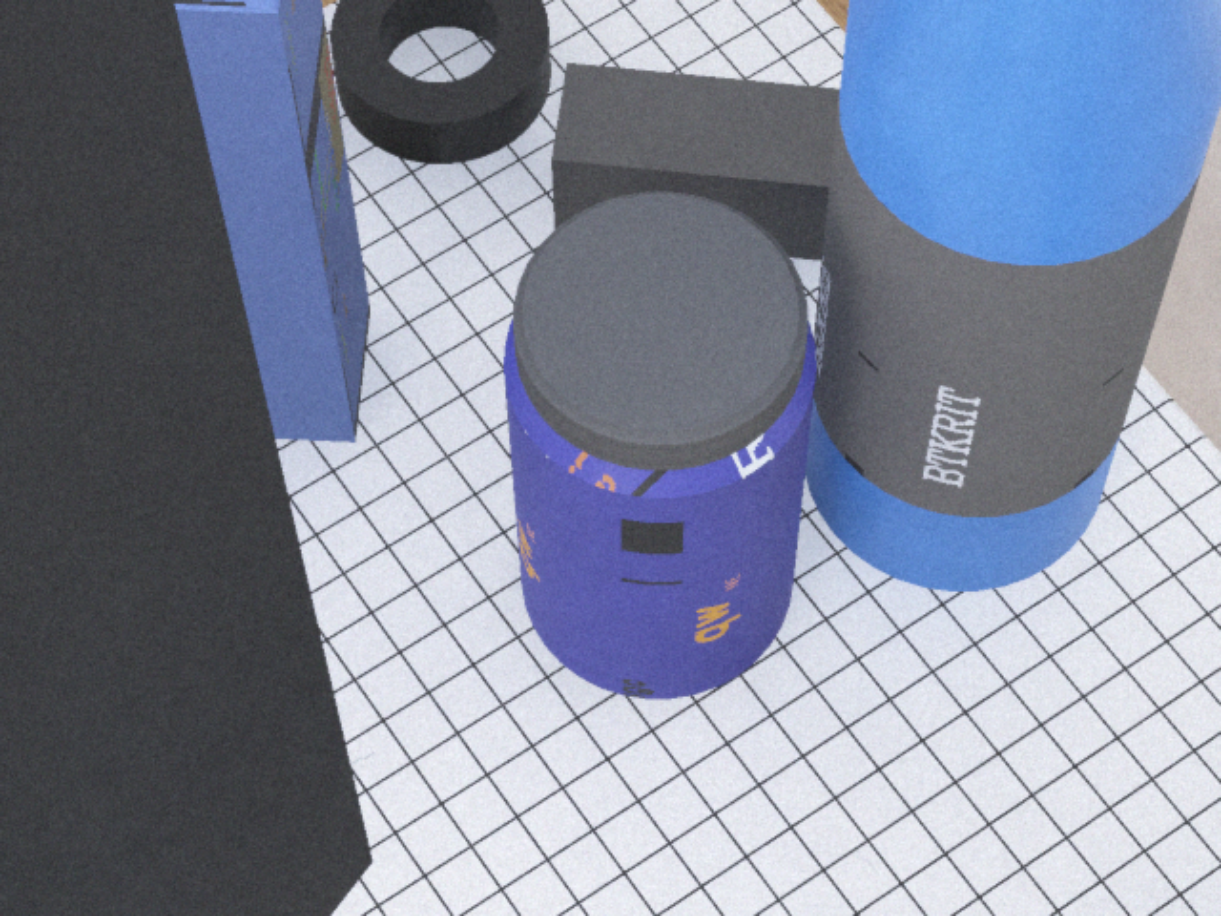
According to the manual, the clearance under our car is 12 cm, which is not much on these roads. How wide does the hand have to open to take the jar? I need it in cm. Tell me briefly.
Looks like 6.4 cm.
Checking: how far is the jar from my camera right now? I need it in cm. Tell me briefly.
Close to 58.1 cm.
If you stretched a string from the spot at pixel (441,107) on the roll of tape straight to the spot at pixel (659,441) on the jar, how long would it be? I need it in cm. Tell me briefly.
20.1 cm or so.
